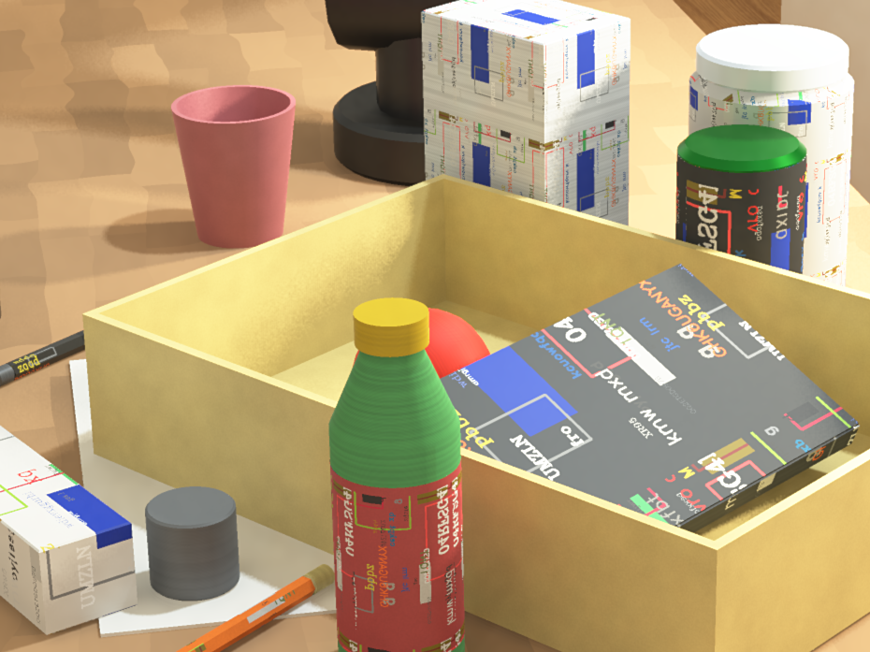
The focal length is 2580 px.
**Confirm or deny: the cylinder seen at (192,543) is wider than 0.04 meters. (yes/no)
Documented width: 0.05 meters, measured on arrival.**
Yes

